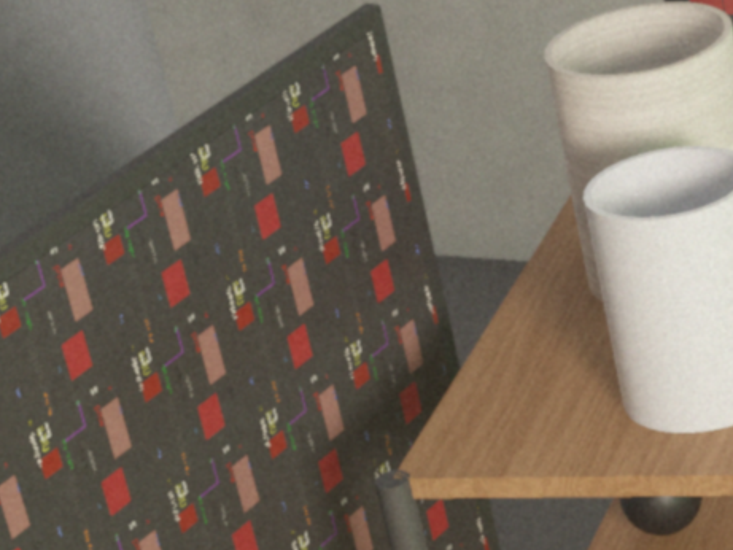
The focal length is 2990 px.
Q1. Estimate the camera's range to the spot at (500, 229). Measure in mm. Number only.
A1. 3987

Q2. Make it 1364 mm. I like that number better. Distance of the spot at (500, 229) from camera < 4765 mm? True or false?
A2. True

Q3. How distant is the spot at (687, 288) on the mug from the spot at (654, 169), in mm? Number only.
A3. 68

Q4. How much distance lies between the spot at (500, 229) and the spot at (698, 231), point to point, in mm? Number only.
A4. 2853

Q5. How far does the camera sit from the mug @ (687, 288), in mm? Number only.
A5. 1145

